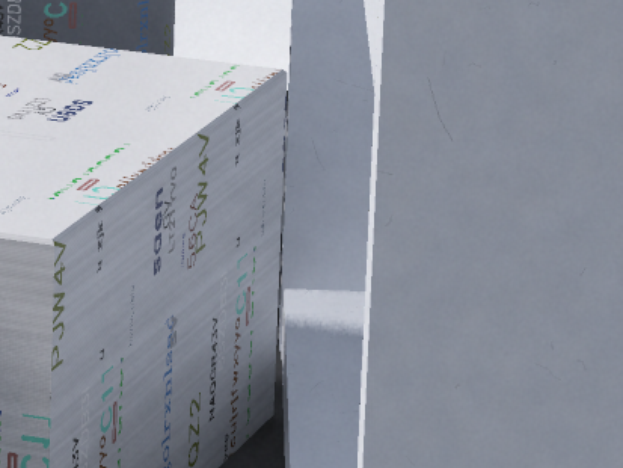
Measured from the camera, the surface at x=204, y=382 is 833 mm away.
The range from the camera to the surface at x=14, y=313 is 748 mm.
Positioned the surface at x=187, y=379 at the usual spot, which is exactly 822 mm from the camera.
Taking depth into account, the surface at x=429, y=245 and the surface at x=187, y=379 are 358 mm apart.
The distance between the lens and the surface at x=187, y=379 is 822 mm.
